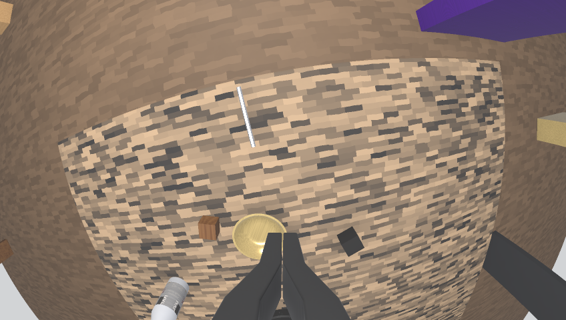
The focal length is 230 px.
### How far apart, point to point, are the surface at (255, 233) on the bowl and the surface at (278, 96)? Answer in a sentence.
Taking depth into account, the surface at (255, 233) on the bowl and the surface at (278, 96) are 0.21 metres apart.

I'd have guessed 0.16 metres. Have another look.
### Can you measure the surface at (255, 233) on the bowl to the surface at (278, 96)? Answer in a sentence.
The surface at (255, 233) on the bowl and the surface at (278, 96) are 0.21 metres apart.

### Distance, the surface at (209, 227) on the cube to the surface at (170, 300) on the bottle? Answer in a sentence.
A string stretched from the surface at (209, 227) on the cube to the surface at (170, 300) on the bottle would measure 0.17 metres.

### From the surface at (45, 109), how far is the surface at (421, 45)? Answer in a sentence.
Taking depth into account, the surface at (45, 109) and the surface at (421, 45) are 2.2 metres apart.

